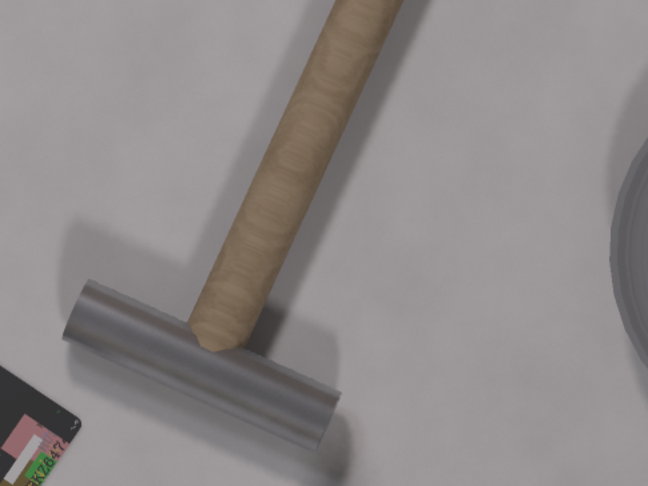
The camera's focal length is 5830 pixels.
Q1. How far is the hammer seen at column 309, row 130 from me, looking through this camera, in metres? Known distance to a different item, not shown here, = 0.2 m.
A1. 2.32 m or so.

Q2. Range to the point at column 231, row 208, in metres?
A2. It's about 2.34 m away.

